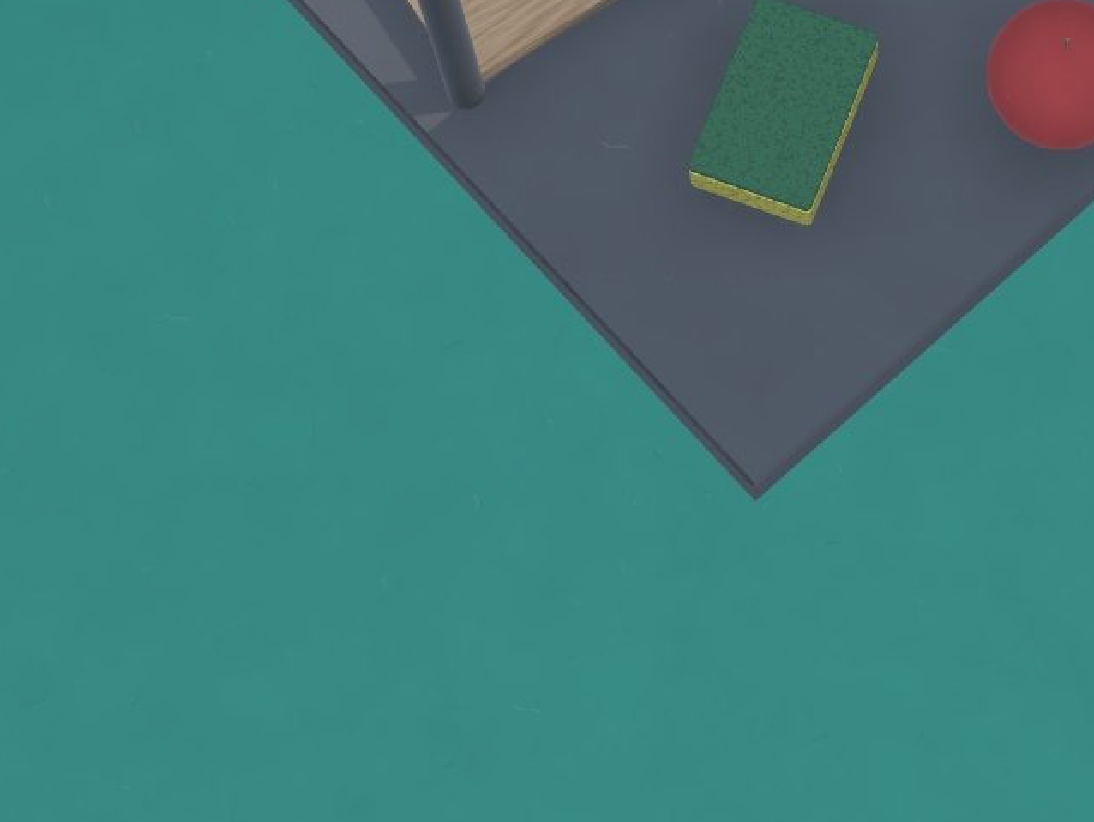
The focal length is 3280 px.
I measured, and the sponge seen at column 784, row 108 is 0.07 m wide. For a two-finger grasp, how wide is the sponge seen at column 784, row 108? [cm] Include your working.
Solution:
True size ≈ 7.0 cm (your figure)
So the width is 7.0 cm.
